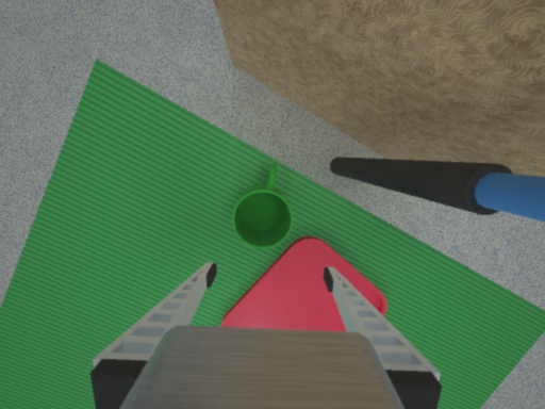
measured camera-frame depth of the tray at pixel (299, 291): 455 mm.
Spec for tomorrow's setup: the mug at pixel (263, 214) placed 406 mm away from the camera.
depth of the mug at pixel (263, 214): 420 mm.
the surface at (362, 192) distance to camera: 1258 mm.
